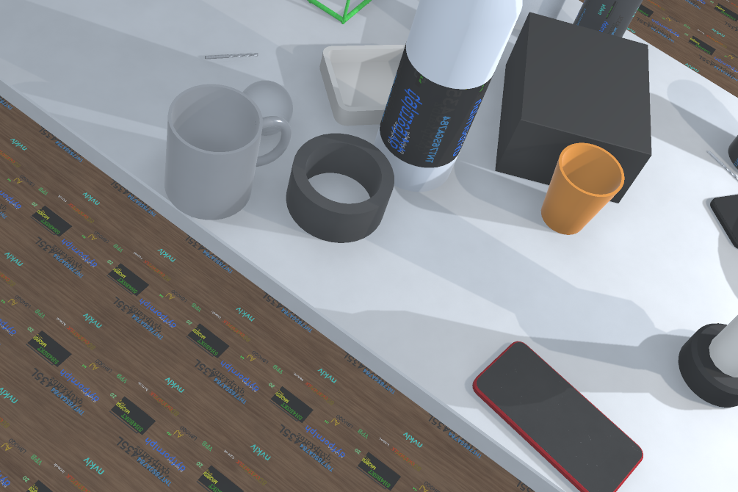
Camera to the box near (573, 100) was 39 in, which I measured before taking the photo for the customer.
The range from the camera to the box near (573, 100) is 39 in.
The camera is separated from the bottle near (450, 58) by 33 in.
